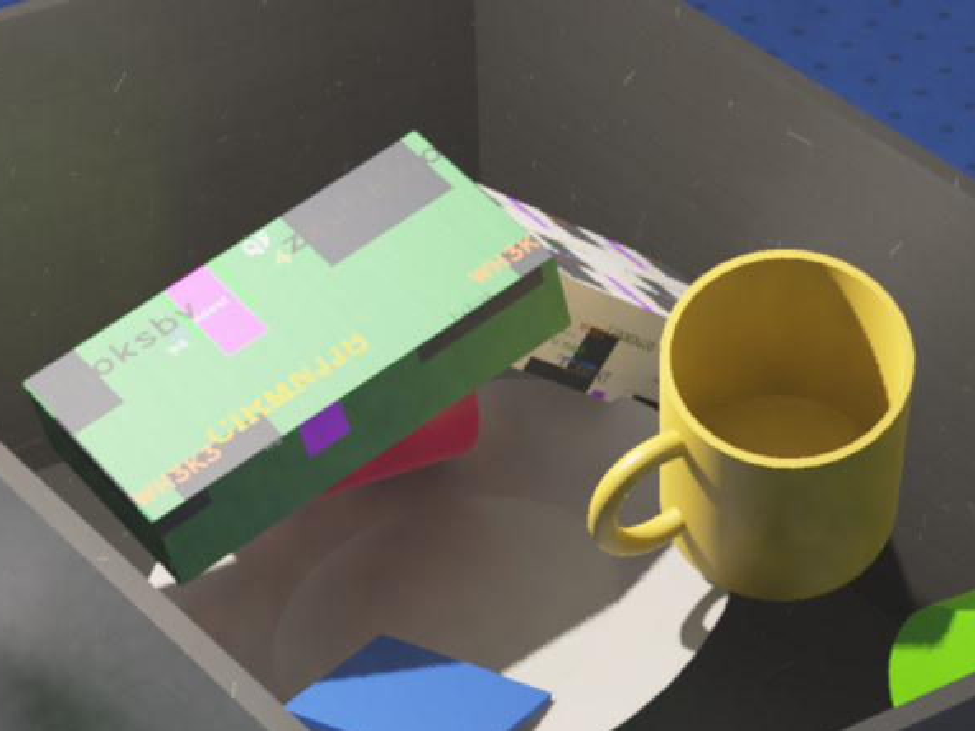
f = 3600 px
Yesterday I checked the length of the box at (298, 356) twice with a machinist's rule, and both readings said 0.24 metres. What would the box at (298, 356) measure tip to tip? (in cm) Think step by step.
Real span ~ 24.0 cm (as stated)
So the length is 24.0 cm.
